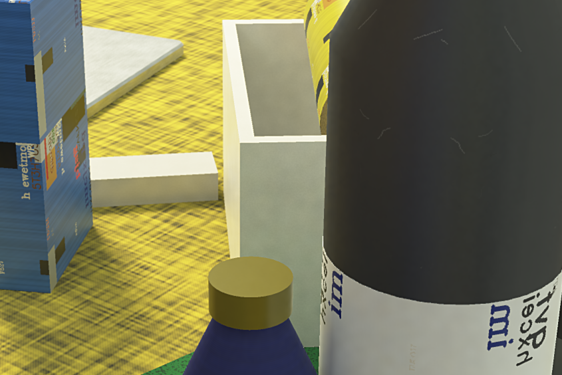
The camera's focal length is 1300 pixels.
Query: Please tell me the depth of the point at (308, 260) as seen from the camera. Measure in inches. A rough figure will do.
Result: Its depth is about 27 in.
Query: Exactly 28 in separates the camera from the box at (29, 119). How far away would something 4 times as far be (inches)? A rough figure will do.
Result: Going by the figure you gave, it's 112 in.
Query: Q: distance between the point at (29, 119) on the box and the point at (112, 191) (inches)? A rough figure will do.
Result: Straight line: 6 in.
